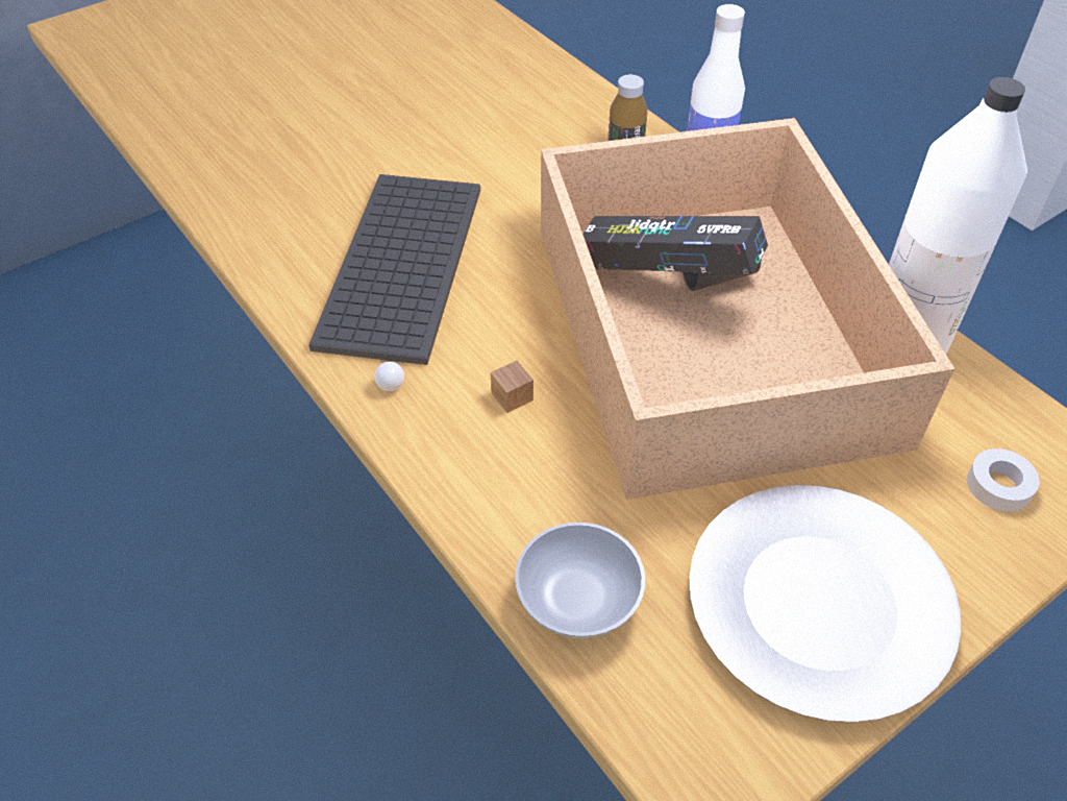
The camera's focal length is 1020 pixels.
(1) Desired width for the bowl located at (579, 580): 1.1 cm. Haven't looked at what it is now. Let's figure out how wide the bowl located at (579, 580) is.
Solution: approximately 11.2 cm
